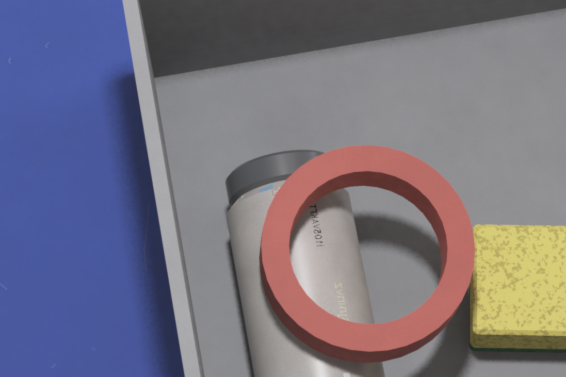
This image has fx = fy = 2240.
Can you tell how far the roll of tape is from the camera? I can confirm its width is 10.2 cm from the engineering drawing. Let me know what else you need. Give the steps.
True span = 10.2 cm (from the question)
Endpoints: (268, 208), (462, 298)
Span in pixels = sqrt((462 - 268)**2 + (298 - 208)**2) = 214 px
Distance from the camera = focal length * true span / span in pixels = 2240 * 10.2 / 214 = 106.8 cm
